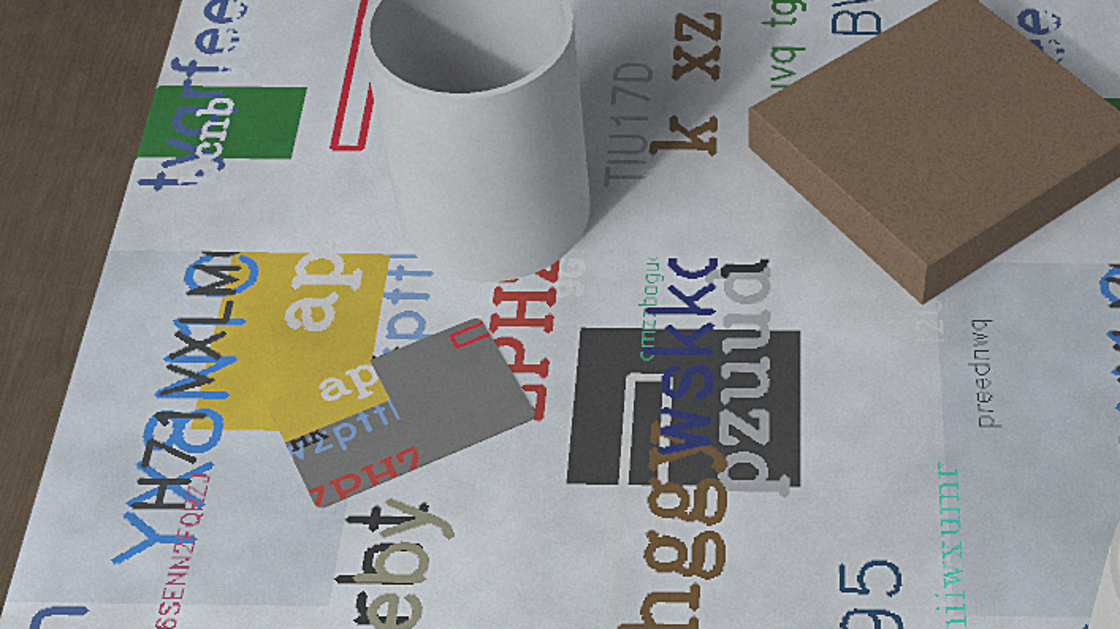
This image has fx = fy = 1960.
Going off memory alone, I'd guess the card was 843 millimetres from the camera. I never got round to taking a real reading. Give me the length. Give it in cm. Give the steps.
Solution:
Distance ≈ 72.4 cm
Edge pixels: (292, 456), (508, 365)
Size in pixels = √((508 - 292)² + (456 - 365)²) = 234 px
Real size = distance × size in pixels / focal length = 72.4 × 234 / 1960 = 8.6 cm
